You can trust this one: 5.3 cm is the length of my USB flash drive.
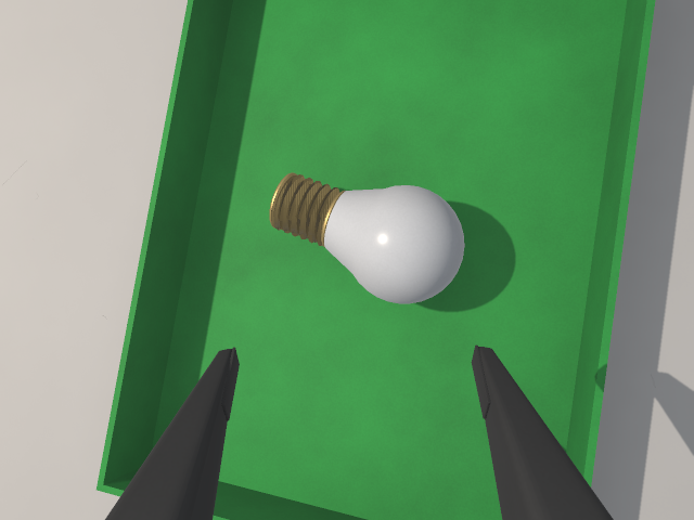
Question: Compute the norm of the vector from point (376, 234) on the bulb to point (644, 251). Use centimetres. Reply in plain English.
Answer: The distance is about 11.5 cm.

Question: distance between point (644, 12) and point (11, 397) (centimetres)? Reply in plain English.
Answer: Looks like 33.9 cm.

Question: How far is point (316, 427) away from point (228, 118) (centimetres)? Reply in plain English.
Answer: 15.4 cm or so.

